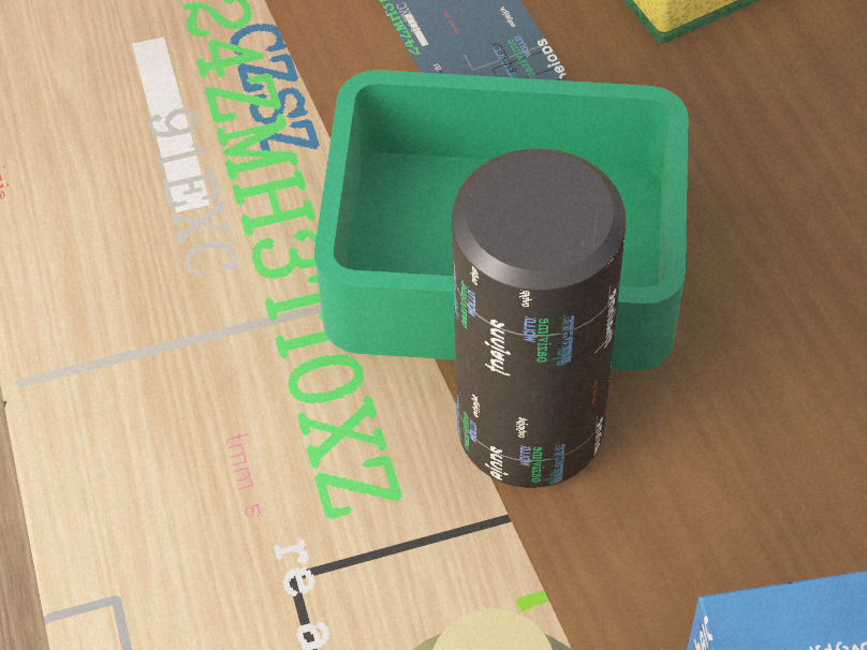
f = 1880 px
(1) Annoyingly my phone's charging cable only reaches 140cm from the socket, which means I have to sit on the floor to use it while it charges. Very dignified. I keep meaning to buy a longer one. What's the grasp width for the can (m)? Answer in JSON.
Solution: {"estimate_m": 0.051}
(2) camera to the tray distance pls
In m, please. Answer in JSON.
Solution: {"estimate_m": 0.737}
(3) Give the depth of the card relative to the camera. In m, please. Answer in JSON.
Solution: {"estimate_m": 0.784}
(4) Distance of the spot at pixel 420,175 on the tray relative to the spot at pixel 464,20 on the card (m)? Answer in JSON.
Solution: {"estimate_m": 0.084}
